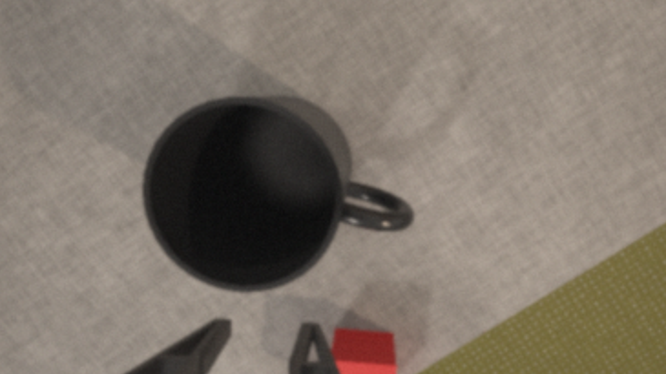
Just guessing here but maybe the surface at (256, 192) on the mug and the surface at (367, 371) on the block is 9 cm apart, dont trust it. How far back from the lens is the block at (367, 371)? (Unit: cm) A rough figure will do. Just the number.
28

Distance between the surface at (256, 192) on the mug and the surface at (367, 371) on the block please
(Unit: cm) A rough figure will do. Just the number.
13

